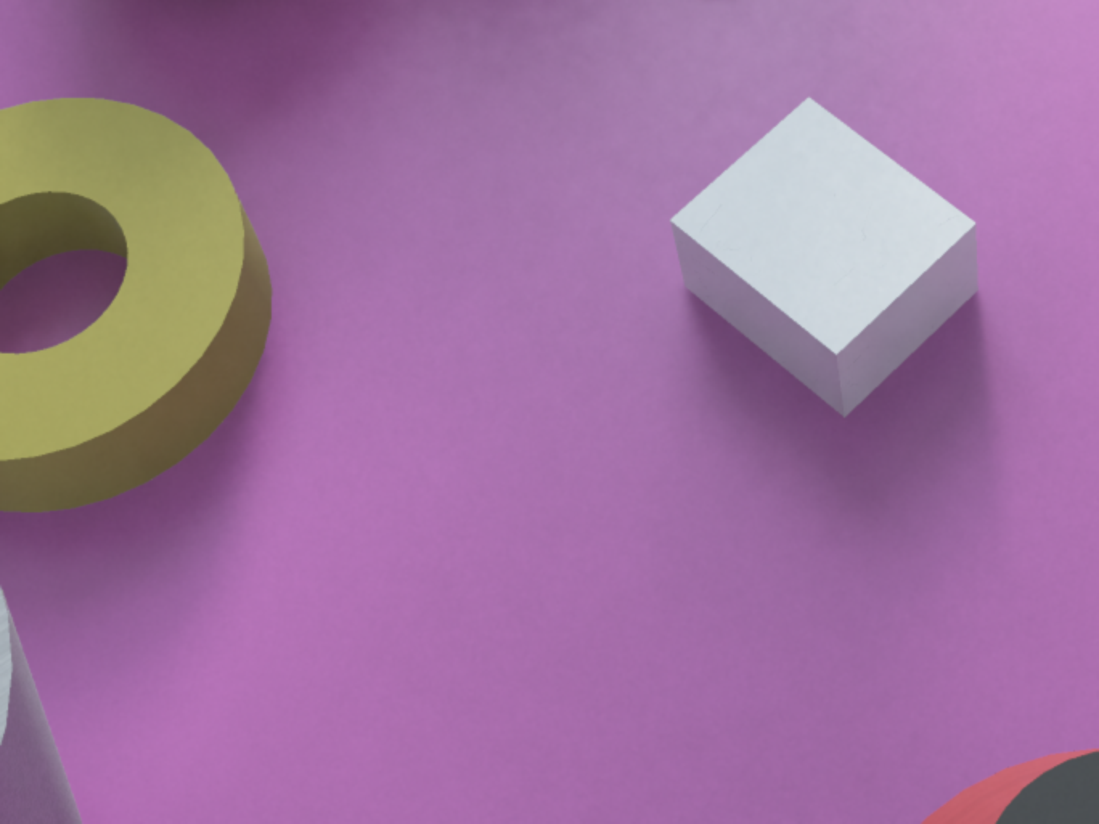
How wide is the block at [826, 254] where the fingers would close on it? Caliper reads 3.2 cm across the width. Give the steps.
Real size = 3.2 cm (given)
There's nothing to calculate: the width is 3.2 cm.
